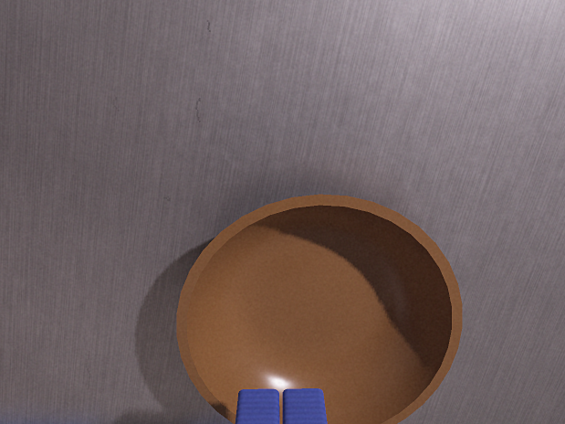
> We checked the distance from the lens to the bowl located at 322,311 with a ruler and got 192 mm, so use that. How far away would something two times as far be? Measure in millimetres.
384 mm
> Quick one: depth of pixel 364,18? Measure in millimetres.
roughly 163 mm
